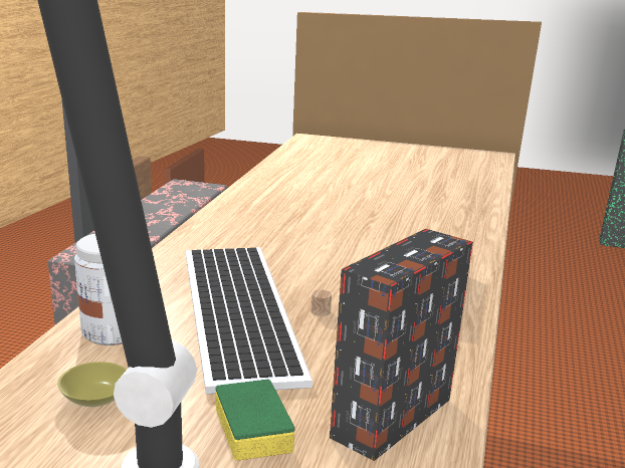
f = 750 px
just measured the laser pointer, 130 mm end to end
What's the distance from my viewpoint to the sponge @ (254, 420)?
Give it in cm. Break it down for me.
Real span ~ 7.3 cm
Edge pixels: (221, 423), (288, 414)
Span in pixels = sqrt((288 - 221)**2 + (423 - 414)**2) = 68 px
Distance from the camera = focal length * real span / span in pixels = 750 * 7.3 / 68 = 80.5 cm
